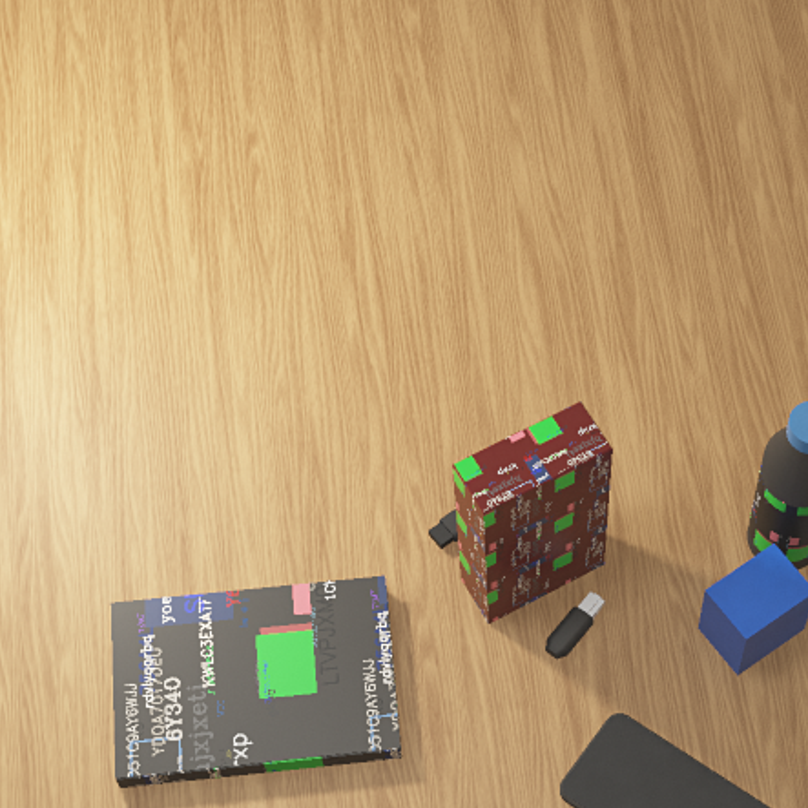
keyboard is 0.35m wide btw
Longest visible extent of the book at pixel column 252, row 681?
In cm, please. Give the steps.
Distance ≈ 131.2 cm
Opposite edges: (114, 695), (392, 667)
Size in pixels = √((392 − 114)² + (695 − 667)²) = 279 px
Focal length ≈ 2050 px
Actual size = distance × size in pixels ÷ focal length = 131.2 × 279 ÷ 2050 = 17.9 cm
